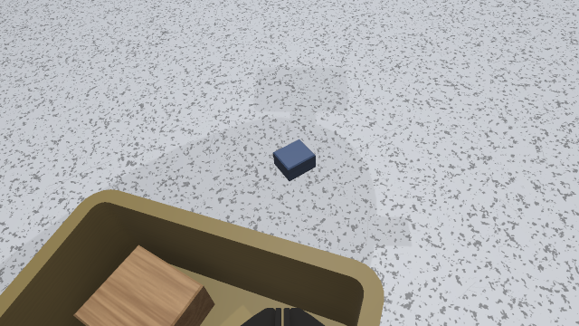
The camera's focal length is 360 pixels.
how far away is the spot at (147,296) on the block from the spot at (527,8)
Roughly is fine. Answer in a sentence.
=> The distance is about 18 in.
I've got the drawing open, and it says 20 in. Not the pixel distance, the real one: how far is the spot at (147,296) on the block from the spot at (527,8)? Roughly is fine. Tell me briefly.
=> Based on your figure, 20 in.
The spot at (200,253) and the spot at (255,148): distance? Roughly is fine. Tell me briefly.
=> 5 in
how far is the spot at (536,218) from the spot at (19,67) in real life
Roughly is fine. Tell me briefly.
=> 21 in
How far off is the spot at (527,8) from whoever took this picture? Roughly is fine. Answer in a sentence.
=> The depth is 17 in.
